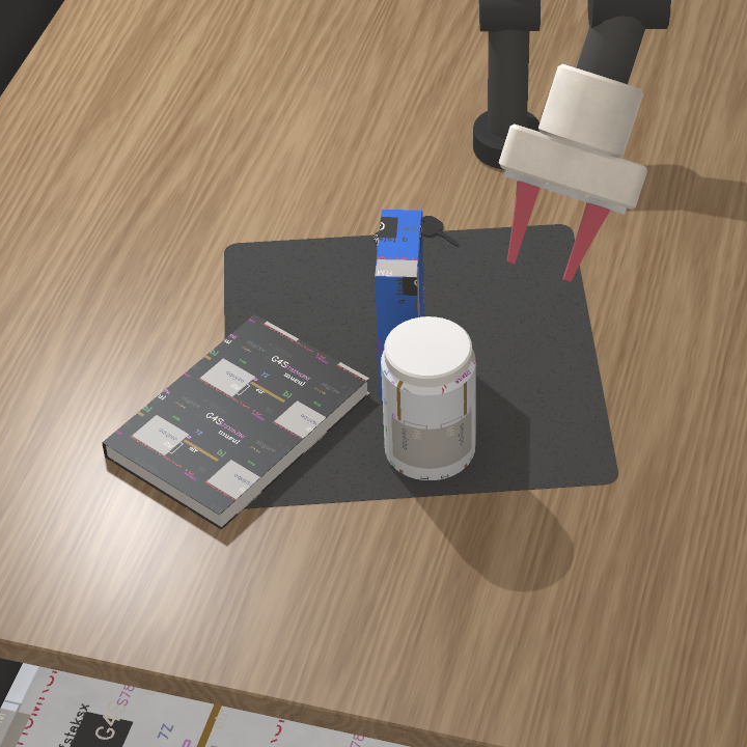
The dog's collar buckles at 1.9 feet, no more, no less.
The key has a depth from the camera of 7.1 feet.
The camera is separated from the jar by 6 feet.
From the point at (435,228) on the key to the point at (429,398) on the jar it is 1.2 feet.
